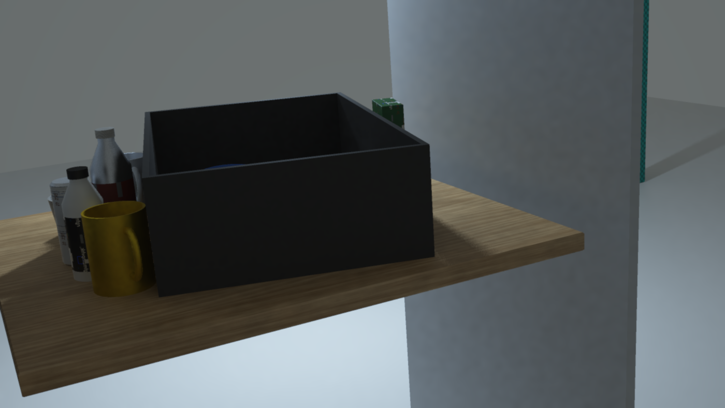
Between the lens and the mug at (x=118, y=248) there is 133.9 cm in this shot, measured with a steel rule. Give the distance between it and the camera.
133.9 cm.
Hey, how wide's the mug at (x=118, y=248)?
10 cm.
